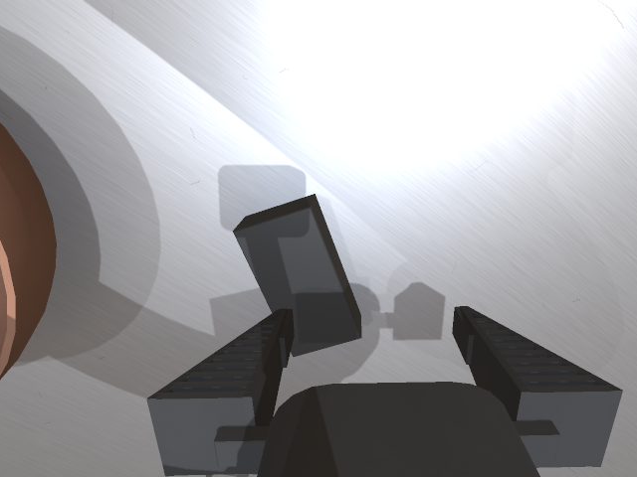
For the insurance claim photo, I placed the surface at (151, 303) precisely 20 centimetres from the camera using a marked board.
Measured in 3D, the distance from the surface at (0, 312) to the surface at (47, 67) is 11 centimetres.
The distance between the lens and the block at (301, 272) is 16 centimetres.
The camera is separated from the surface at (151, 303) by 20 centimetres.
